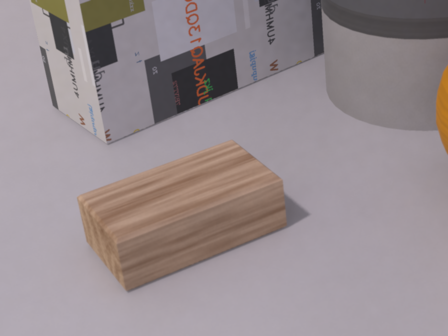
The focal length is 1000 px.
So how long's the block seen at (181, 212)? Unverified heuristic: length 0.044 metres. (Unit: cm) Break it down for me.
Depth: about 34.9 cm
Edge pixels: (91, 247), (280, 178)
Apparent span = sqrt((280 - 91)^2 + (247 - 178)^2) = 201 px
Actual span = depth * apparent span / focal length = 34.9 * 201 / 1000 = 7.0 cm
